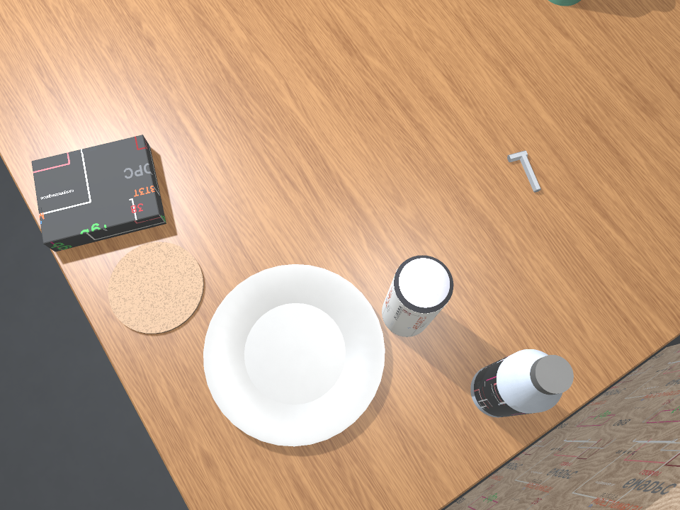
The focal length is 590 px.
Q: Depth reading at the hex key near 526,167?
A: 69.3 centimetres
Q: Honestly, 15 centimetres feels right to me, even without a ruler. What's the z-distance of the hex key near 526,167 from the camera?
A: 69.3 centimetres
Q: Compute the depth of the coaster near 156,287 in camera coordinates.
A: 64.6 centimetres
